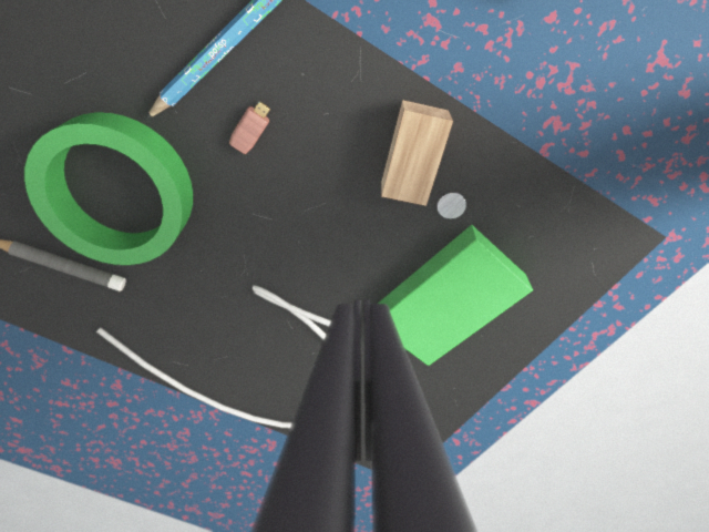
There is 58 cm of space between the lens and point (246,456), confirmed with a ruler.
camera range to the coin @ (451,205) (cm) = 39.9
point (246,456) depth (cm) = 58
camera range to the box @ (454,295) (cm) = 41.7
